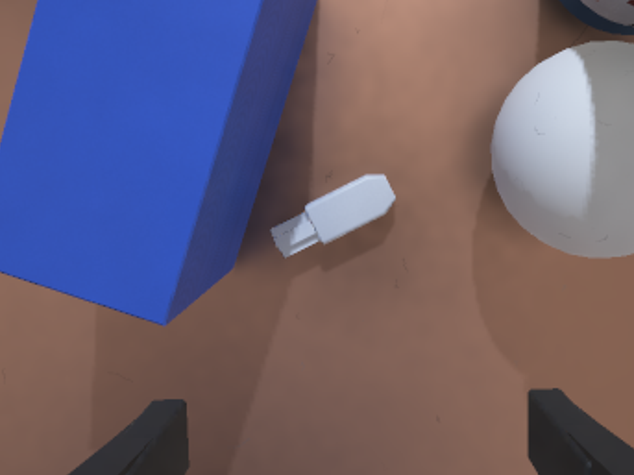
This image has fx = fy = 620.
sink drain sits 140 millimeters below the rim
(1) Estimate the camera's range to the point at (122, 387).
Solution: About 251 millimeters
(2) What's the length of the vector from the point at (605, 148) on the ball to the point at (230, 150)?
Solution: About 99 millimeters
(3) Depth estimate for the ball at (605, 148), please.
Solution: About 156 millimeters
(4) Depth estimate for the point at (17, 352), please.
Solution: About 253 millimeters
